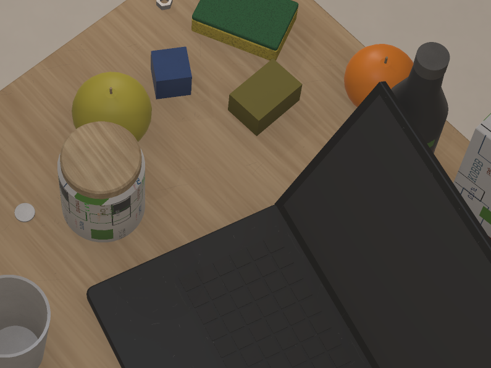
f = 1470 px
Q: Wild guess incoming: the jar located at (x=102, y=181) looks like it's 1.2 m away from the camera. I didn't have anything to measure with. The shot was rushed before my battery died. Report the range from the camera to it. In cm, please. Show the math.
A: Real size ≈ 8.3 cm
Endpoints: (58, 182), (144, 182)
Size in the image = 144 - 58 = 86 px
Distance = focal length * real size / size in the image = 1470 * 8.3 / 86 = 141.9 cm
